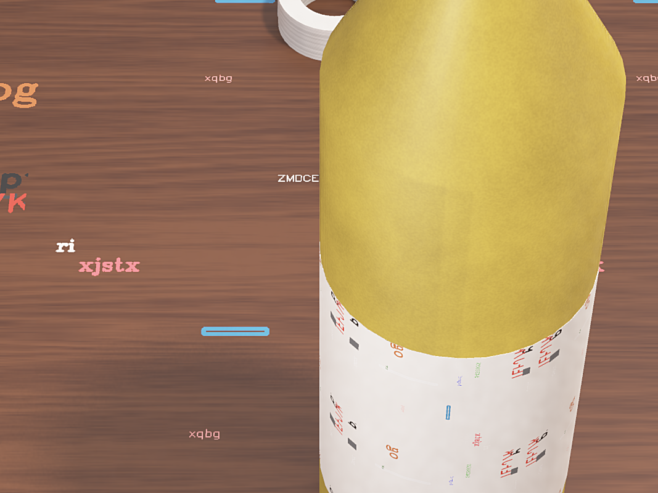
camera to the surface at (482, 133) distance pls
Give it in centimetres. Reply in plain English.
The camera is separated from the surface at (482, 133) by 60 cm.
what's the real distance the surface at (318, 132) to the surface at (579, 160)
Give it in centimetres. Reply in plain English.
In the real scene, the surface at (318, 132) and the surface at (579, 160) are separated by 33 cm, point to point.
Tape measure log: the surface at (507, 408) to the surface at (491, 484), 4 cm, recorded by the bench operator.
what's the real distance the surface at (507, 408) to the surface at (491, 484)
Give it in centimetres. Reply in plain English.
The distance from the surface at (507, 408) to the surface at (491, 484) is 4 cm.
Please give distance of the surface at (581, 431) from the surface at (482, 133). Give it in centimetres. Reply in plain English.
Measured in 3D, the distance from the surface at (581, 431) to the surface at (482, 133) is 25 cm.
